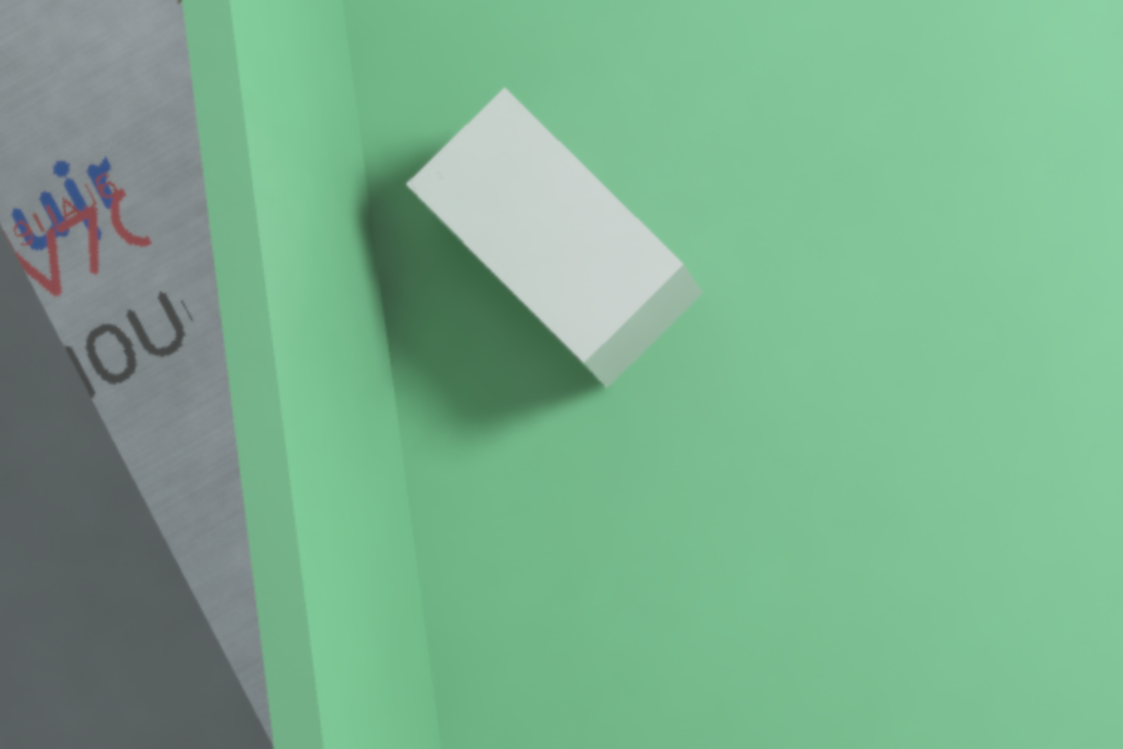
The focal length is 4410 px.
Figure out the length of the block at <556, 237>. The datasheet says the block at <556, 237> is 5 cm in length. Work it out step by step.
Physical span = 5.0 cm, as given
There's nothing to calculate: the length is 5.0 cm.
